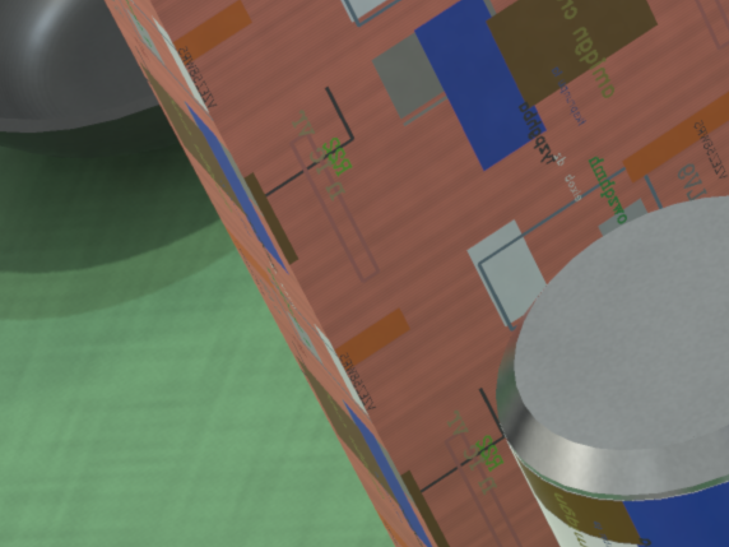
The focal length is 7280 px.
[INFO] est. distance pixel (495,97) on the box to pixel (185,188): 7.8 inches
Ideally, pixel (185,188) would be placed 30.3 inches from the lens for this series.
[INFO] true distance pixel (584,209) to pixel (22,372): 7.2 inches
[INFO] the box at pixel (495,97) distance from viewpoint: 40 inches
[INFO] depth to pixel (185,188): 47.6 inches
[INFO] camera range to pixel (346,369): 40.4 inches
